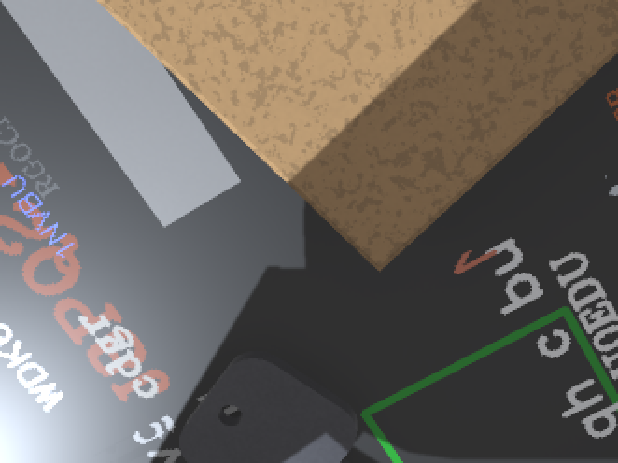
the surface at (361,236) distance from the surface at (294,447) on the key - 0.05 meters
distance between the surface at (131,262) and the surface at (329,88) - 0.052 meters
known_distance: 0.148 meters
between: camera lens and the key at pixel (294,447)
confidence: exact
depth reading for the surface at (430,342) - 0.142 meters
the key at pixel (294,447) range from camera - 0.148 meters
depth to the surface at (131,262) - 0.144 meters
